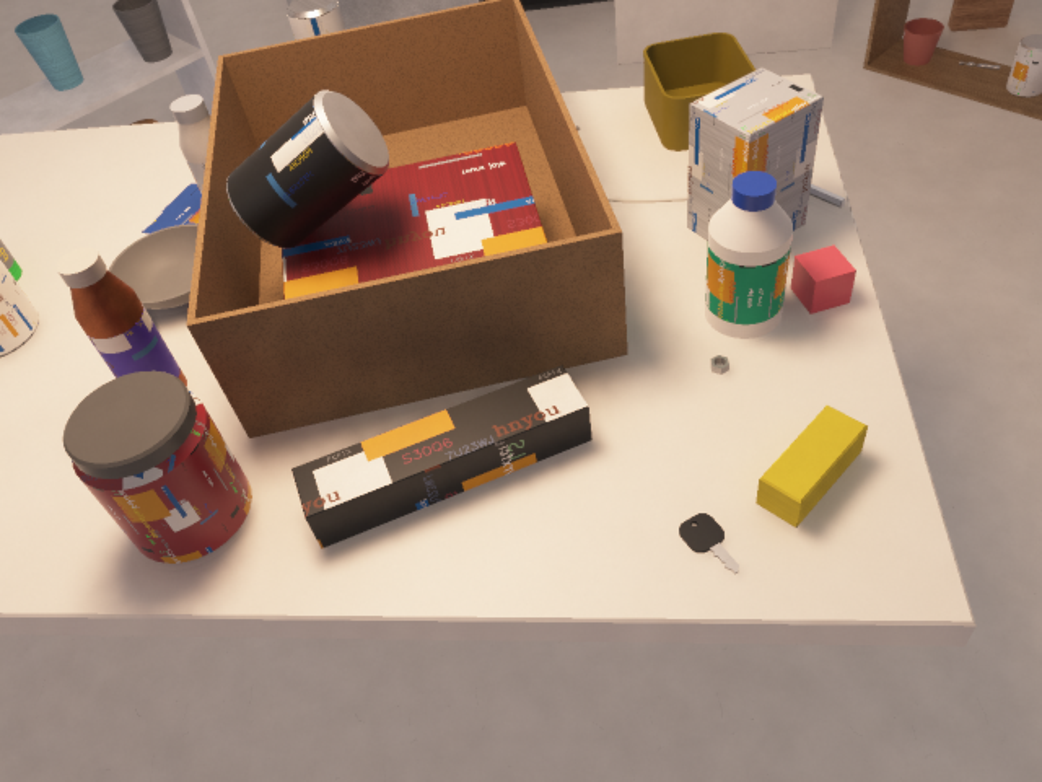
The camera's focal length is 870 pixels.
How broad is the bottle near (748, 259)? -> 2.3 inches
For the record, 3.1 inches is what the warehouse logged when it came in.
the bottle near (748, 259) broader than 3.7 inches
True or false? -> false
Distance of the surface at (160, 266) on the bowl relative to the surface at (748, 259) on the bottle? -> 29.3 inches
